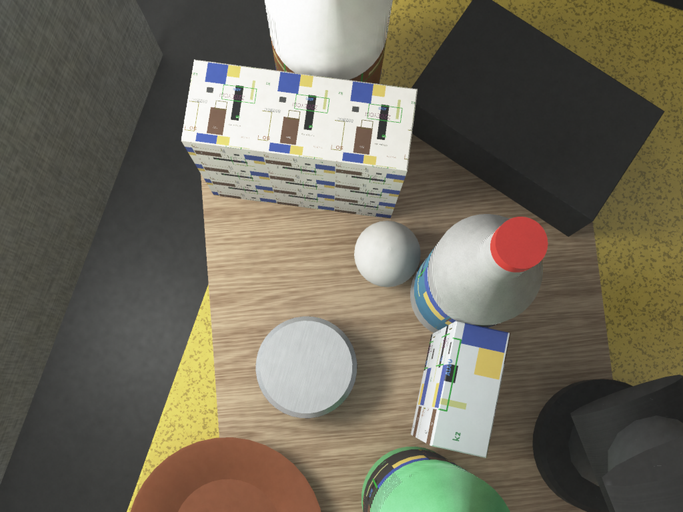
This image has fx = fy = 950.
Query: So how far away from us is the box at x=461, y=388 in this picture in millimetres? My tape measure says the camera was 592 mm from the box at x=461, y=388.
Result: 592 mm.
